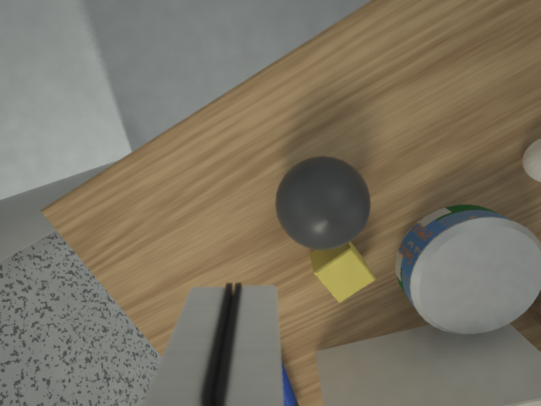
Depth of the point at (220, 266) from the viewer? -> 9.3 inches, roughly.
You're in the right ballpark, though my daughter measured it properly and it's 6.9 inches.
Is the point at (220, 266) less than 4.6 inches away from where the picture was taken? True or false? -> False.
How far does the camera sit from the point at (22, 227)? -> It's 14.8 inches away.
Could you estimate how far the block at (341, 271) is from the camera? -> It's 5.9 inches away.
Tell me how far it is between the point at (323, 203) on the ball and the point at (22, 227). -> It comes to 16.2 inches.
